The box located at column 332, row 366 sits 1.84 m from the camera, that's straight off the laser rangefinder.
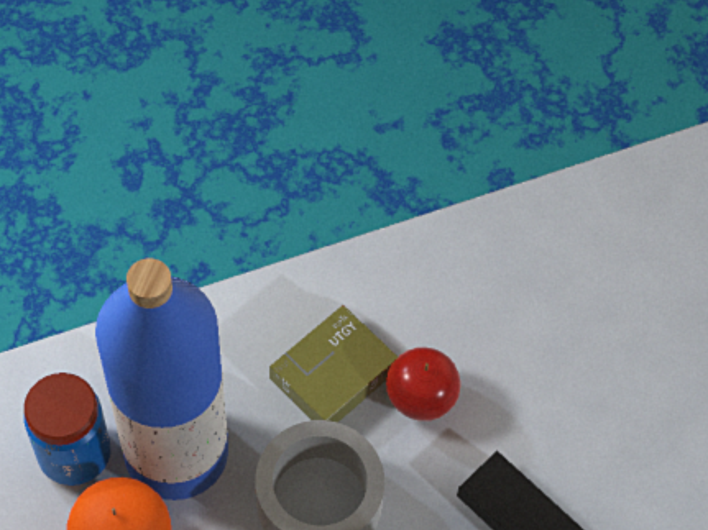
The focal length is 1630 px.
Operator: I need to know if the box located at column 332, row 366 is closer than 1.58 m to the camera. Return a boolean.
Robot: False
